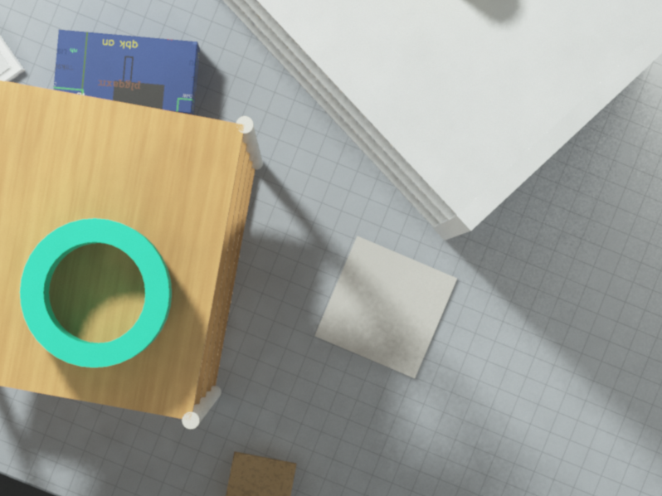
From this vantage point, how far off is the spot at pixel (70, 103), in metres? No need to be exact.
~2.1 m
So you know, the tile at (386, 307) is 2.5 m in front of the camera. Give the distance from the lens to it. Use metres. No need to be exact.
2.5 m
